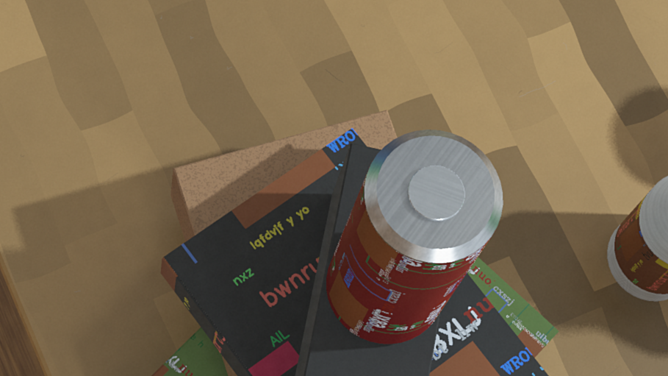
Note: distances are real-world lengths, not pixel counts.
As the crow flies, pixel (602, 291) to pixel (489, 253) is 6.7 cm.
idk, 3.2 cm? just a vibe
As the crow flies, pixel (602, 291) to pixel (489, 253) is 6.7 cm.
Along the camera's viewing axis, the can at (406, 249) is 64.2 cm out.
